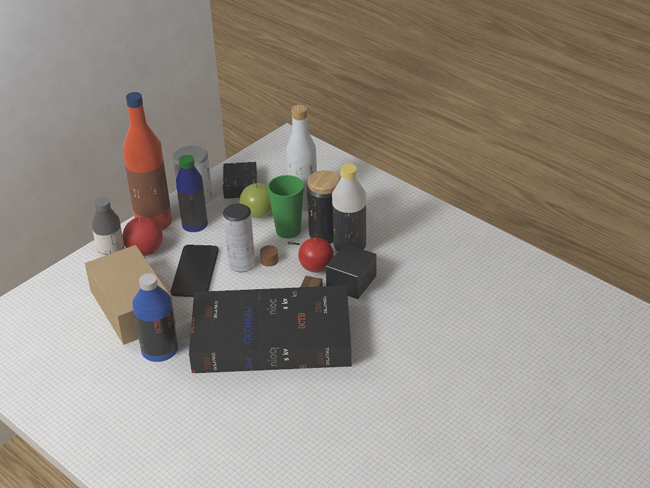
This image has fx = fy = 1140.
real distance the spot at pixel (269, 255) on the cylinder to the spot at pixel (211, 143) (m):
0.69
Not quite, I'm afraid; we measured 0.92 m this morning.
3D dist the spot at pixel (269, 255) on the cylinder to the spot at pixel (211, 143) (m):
0.92
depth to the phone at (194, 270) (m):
2.93
